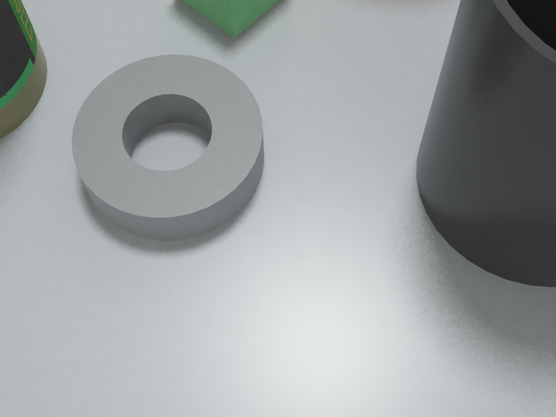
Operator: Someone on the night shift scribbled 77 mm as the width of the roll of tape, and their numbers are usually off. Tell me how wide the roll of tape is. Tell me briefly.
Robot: Something like 67 mm.
